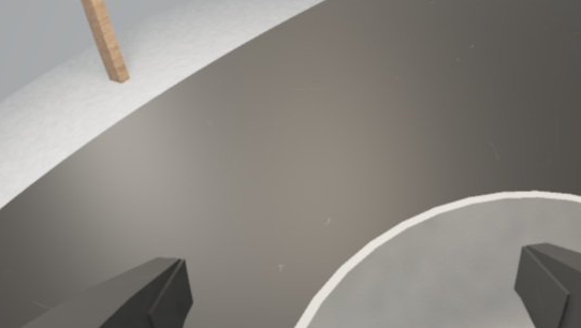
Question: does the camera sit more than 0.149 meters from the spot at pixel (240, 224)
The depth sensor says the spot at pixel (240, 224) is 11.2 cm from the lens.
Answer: No.

